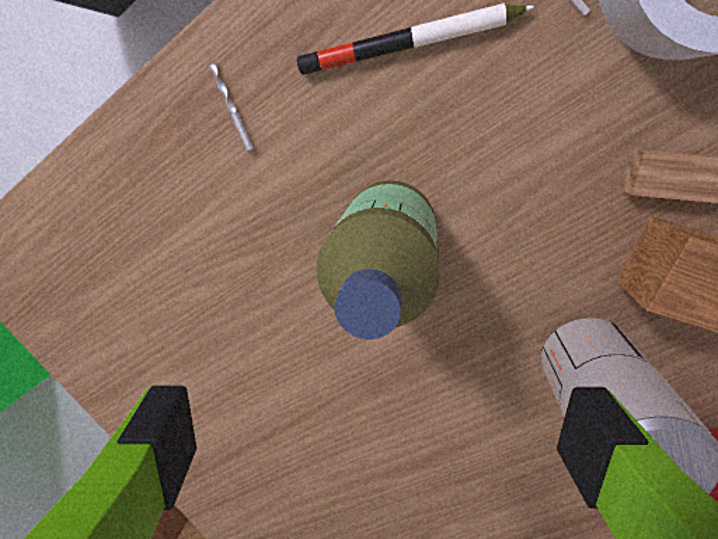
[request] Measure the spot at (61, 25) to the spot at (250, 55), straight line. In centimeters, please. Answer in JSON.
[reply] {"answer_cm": 93}
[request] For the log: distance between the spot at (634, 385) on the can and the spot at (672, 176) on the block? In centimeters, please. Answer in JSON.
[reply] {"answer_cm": 13}
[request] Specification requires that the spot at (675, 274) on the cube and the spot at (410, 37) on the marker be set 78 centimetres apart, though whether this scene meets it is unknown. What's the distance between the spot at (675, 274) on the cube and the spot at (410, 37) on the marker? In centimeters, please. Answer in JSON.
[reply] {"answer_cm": 22}
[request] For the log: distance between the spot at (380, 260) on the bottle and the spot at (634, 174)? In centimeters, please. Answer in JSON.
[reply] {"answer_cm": 19}
